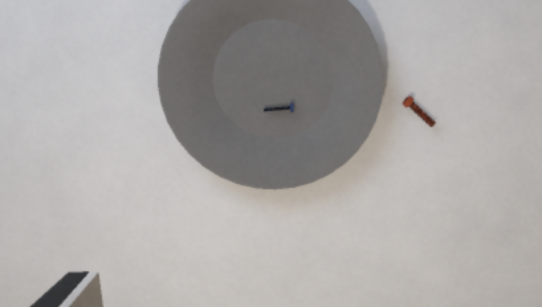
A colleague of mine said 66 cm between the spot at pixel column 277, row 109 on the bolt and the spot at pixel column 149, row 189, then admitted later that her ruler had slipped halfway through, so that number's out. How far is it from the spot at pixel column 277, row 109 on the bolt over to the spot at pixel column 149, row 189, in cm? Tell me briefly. Estimated: 12.2 cm.
